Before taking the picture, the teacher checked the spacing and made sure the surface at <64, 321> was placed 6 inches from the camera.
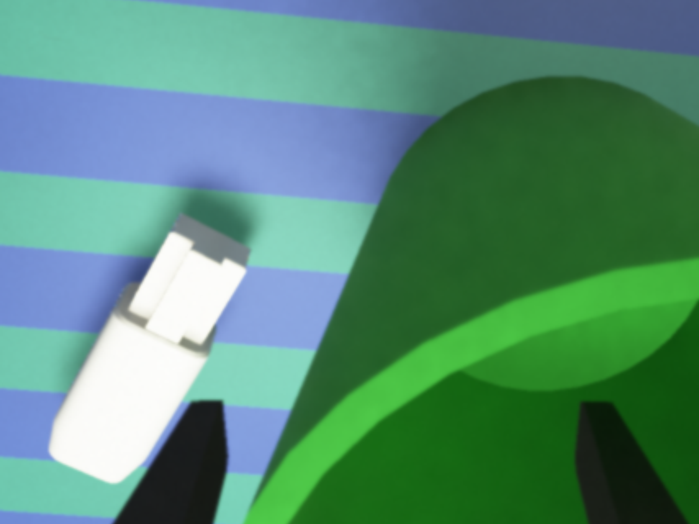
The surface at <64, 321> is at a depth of 6 inches.
